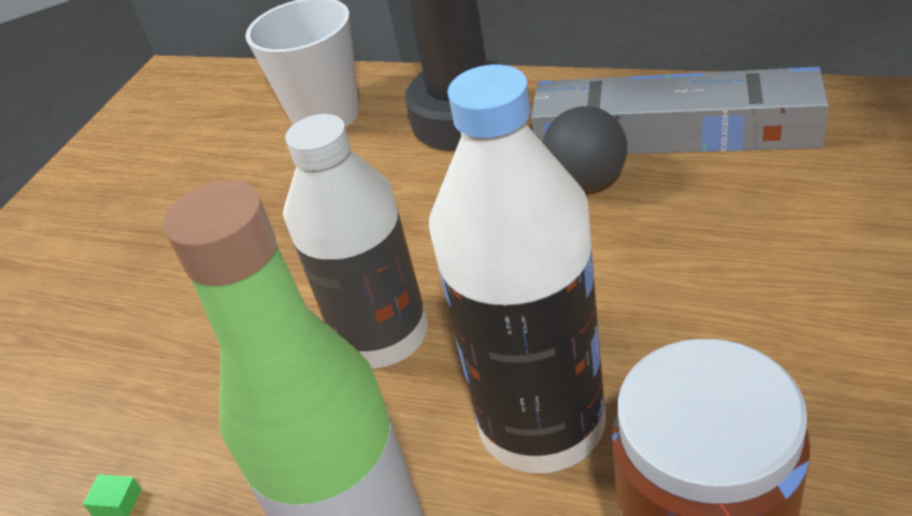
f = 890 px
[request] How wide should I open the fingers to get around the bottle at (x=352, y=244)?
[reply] Just about 0.056 metres.
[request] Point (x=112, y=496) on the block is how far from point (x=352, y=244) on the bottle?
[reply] Around 0.185 metres, point to point.
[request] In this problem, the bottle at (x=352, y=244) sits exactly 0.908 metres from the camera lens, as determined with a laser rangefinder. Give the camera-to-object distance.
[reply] Using the given value, 0.908 metres.
